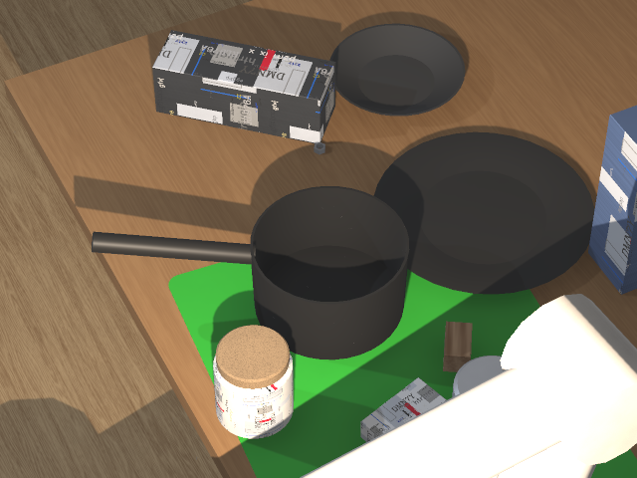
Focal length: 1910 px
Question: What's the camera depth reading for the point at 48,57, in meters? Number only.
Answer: 3.35

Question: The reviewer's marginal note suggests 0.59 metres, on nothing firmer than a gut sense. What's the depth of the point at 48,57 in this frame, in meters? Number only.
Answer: 3.35

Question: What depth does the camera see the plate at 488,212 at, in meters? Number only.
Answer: 2.19

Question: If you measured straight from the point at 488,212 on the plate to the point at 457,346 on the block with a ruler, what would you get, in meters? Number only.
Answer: 0.22

